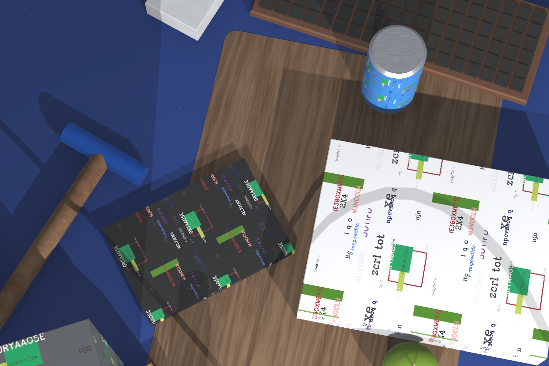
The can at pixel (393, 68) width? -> Around 0.06 m, I'd say.
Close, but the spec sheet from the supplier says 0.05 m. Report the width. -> 0.05 m wide.
